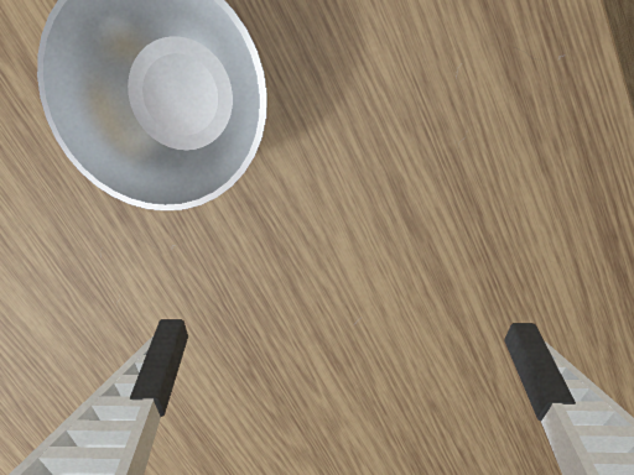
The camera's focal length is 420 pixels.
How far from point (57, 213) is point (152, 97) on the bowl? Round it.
0.11 meters
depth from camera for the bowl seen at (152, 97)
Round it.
0.24 meters
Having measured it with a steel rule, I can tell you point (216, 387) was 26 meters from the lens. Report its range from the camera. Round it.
26 meters can't be right. It looks like about 0.31 meters.
